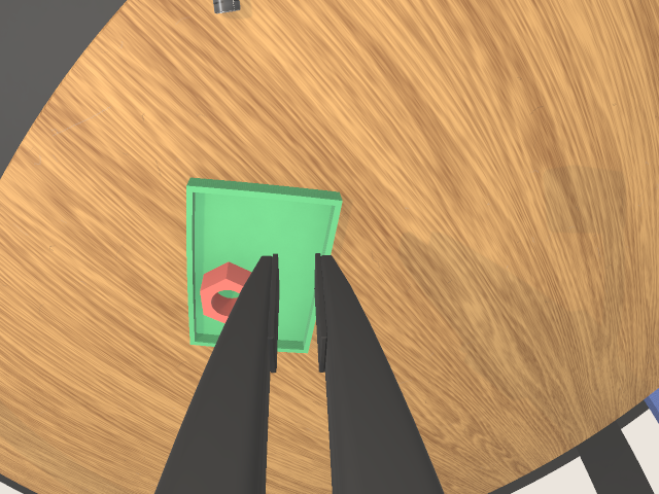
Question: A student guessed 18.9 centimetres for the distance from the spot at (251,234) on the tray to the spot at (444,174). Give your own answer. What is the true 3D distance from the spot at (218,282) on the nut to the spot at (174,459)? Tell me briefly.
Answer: About 19.4 centimetres.

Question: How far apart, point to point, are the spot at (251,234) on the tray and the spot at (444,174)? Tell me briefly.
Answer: I get 13.8 centimetres.

